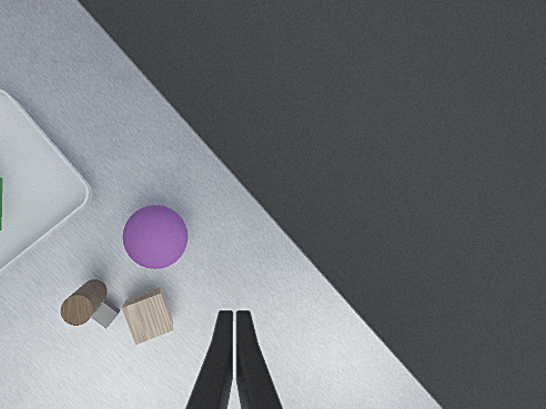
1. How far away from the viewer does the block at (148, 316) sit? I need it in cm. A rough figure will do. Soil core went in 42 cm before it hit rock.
39 cm
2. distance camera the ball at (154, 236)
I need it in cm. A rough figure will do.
37 cm
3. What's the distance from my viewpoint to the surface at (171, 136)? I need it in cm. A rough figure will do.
44 cm
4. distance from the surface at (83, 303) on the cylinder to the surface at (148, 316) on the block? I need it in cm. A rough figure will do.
8 cm
